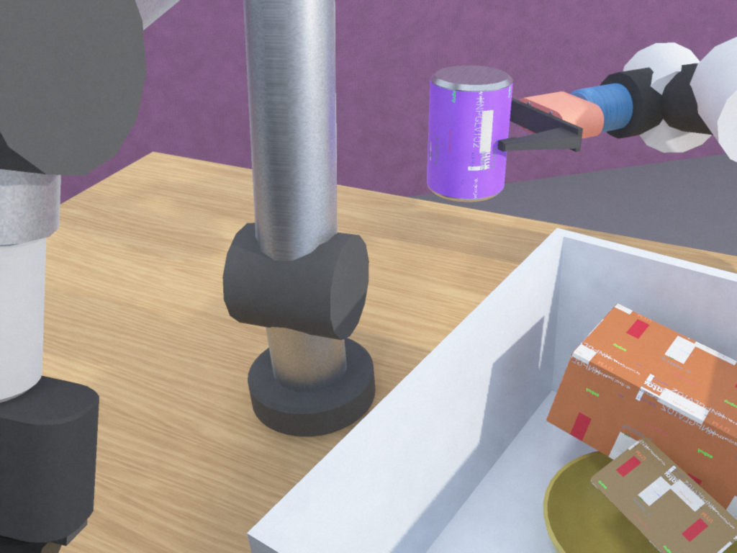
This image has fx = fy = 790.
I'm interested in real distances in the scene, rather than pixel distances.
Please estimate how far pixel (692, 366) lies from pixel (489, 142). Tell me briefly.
Roughly 26cm.
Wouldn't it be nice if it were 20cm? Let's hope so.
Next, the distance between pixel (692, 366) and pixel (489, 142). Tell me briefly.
About 26cm apart.
